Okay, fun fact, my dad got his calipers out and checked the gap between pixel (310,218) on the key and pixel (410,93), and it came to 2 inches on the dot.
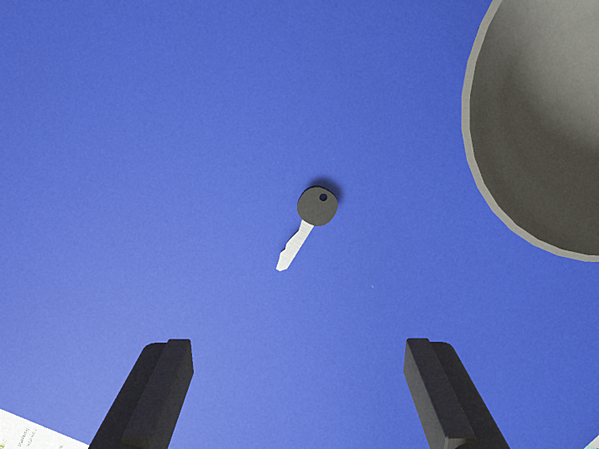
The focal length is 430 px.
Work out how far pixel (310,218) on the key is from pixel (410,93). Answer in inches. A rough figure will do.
2 inches
